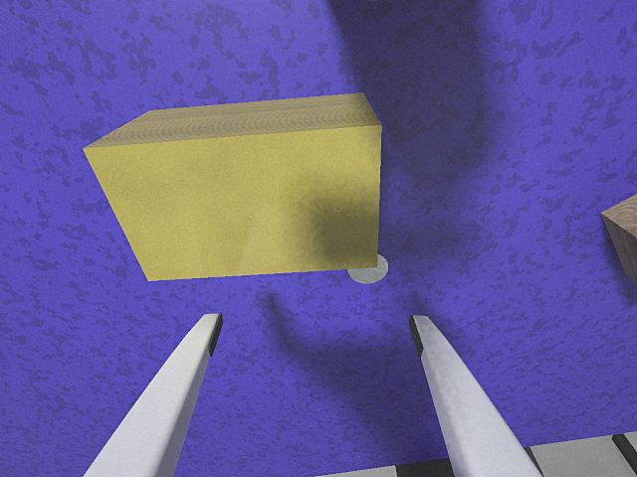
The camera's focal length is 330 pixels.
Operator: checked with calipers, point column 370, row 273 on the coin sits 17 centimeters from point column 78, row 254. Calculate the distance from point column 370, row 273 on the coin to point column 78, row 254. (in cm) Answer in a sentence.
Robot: You said it's 17 centimeters.
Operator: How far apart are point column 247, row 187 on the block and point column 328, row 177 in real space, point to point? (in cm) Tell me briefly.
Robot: 2.8 centimeters
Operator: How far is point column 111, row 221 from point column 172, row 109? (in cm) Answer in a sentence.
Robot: It comes to 7.5 centimeters.
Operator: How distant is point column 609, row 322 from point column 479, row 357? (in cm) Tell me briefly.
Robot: 8.6 centimeters
